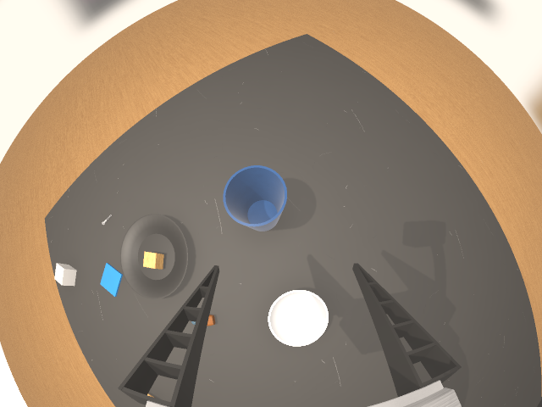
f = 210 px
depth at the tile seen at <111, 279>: 31.8 centimetres
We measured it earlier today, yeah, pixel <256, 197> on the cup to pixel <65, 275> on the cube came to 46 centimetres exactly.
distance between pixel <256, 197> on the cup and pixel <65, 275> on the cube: 46 centimetres
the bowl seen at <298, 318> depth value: 28.9 centimetres
